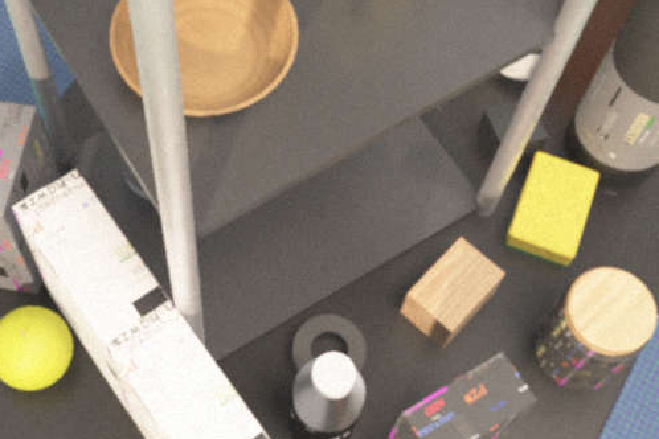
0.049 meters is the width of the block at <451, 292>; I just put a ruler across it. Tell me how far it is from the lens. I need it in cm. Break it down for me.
Physical size = 4.9 cm (from the question)
Edge pixels: (429, 271), (474, 312)
Size in the image = √((474 - 429)² + (312 - 271)²) = 61 px
Focal length ≈ 1130 px
Depth = focal length · physical size / size in the image = 1130 · 4.9 / 61 = 90.8 cm
